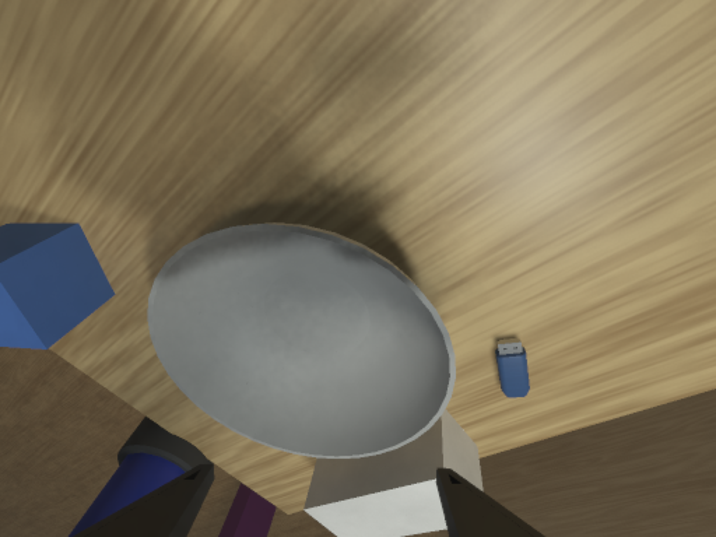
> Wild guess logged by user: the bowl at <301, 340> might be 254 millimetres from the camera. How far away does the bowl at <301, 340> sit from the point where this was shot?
262 millimetres.
